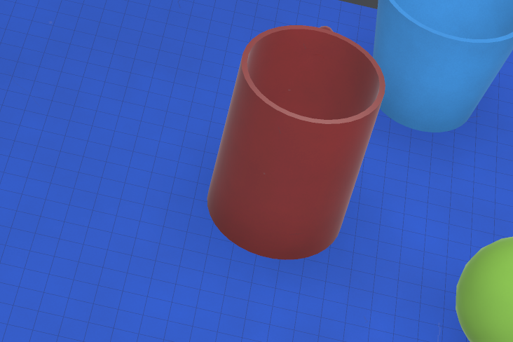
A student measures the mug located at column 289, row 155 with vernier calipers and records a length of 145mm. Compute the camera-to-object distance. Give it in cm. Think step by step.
Real size = 14.5 cm, as given
Opposite edges: (267, 256), (325, 26)
Size in pixels = sqrt((325 - 267)^2 + (256 - 26)^2) = 237 px
Focal length ≈ 1800 px
Depth = focal length * real size / size in pixels = 1800 * 14.5 / 237 = 110.1 cm
